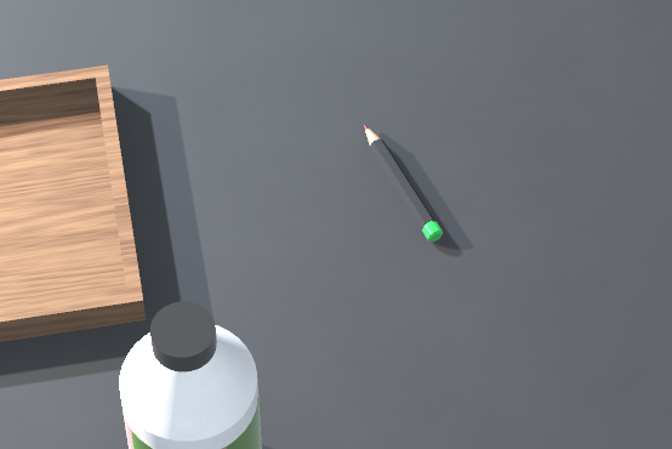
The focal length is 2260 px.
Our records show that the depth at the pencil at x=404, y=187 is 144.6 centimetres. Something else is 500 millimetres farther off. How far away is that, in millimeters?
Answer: That would be 1946 millimetres.
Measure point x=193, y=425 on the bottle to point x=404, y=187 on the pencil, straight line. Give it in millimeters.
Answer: 292 millimetres
